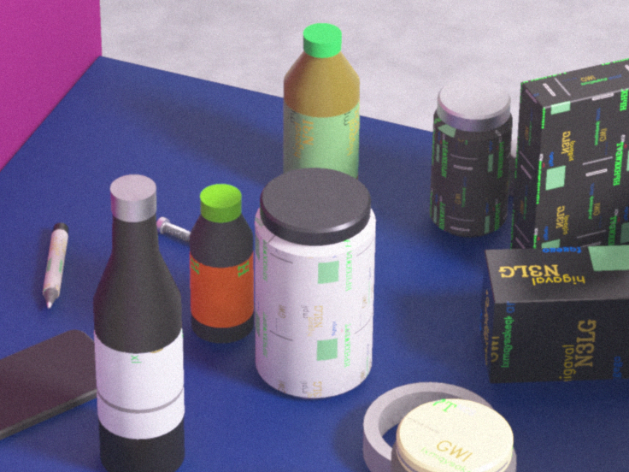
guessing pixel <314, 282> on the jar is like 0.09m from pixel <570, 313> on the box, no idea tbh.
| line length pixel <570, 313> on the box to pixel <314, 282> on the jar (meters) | 0.19 |
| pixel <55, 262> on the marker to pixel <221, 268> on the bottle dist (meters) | 0.16 |
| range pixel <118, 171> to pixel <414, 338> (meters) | 0.32 |
